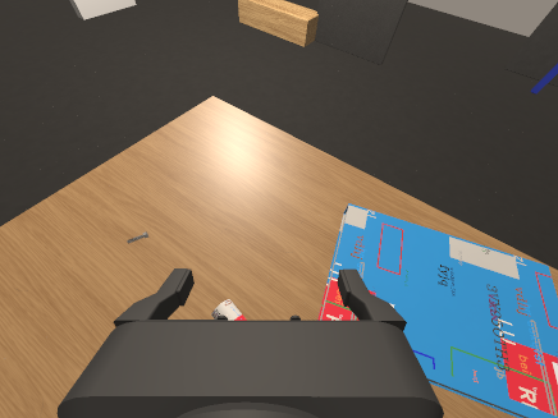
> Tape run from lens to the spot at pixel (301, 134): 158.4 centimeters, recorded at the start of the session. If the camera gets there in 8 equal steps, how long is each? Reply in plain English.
It works out to 19.8 centimeters.
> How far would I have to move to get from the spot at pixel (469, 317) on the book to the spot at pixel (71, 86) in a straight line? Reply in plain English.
It comes to 246.2 centimeters.
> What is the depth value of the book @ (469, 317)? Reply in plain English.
21 centimeters from the camera.
